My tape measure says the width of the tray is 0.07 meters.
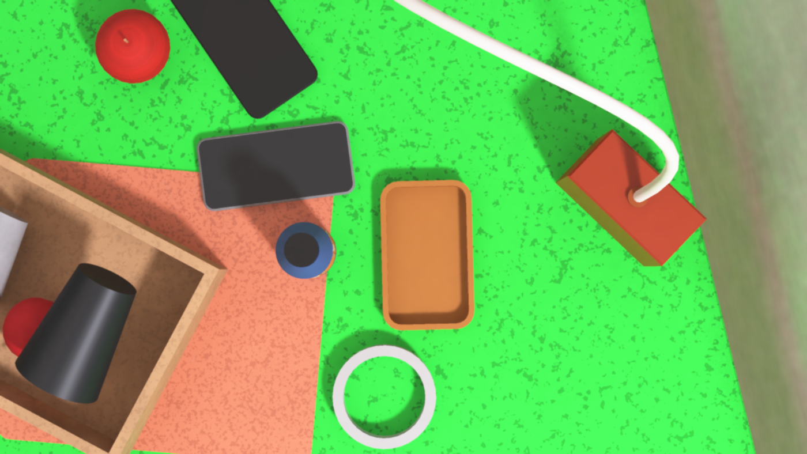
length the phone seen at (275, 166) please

0.12 meters end to end.

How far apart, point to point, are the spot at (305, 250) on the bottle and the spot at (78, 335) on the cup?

I get 0.17 meters.

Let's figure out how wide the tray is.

Based on your figure, 0.07 meters.

